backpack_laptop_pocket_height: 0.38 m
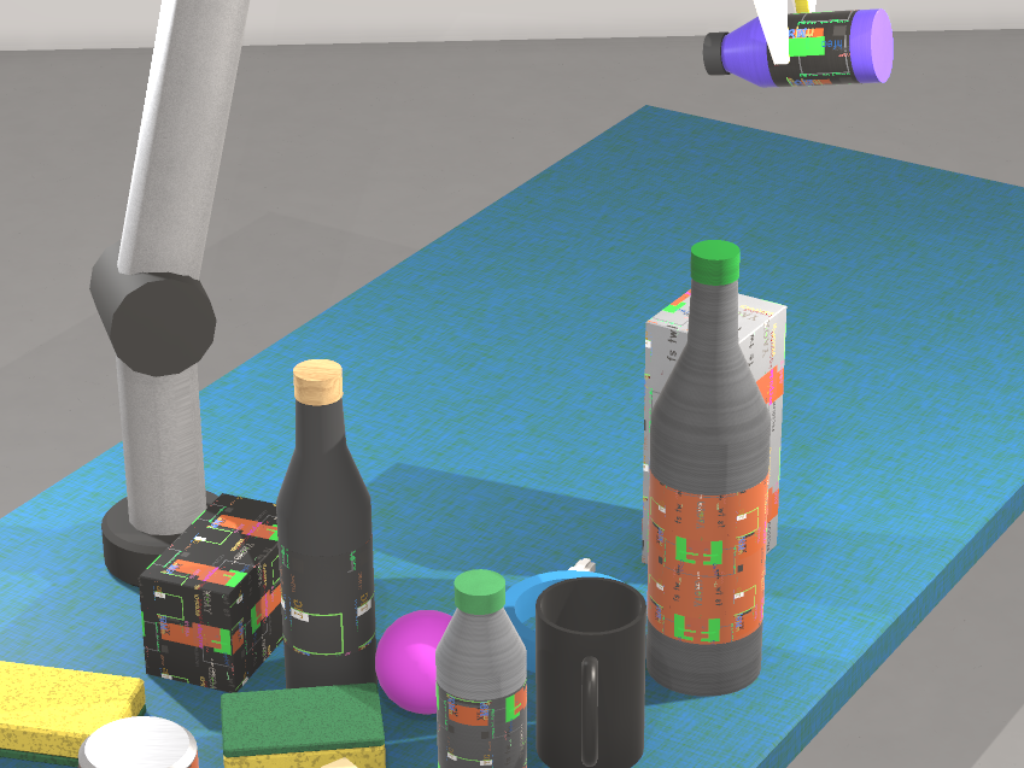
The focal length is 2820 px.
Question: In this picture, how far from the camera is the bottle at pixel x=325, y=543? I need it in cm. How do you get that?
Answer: Actual span ≈ 5.8 cm
Edge pixels: (278, 525), (371, 521)
Span in the image = √((371 − 278)² + (525 − 521)²) = 93 px
Depth = focal length × actual span / span in the image = 2820 × 5.8 / 93 = 175.9 cm
